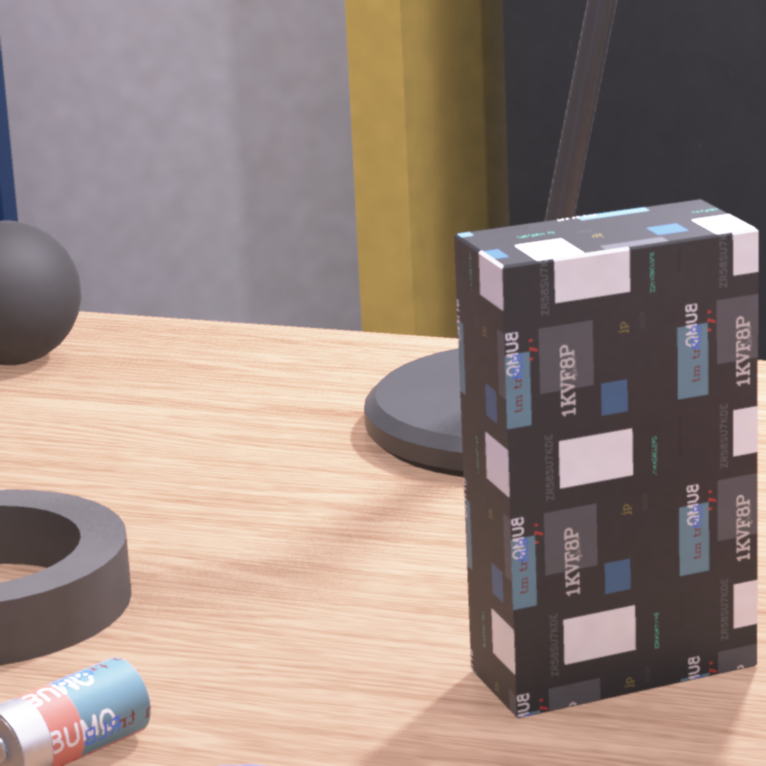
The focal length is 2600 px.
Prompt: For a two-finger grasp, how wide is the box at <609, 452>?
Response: 98 millimeters

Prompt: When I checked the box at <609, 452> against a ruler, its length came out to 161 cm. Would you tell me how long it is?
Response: Roughly 161 millimeters. The 161 cm figure must have the wrong number or unit.

